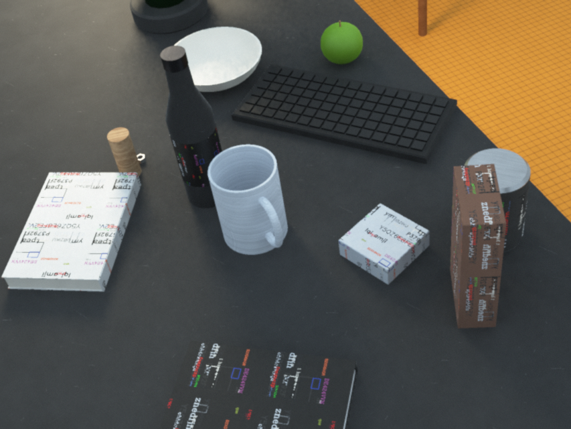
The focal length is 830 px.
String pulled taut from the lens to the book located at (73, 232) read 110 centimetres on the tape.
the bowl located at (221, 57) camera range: 136.9 centimetres
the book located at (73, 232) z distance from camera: 110 centimetres
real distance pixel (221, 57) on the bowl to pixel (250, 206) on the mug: 44.6 centimetres
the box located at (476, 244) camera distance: 84.8 centimetres
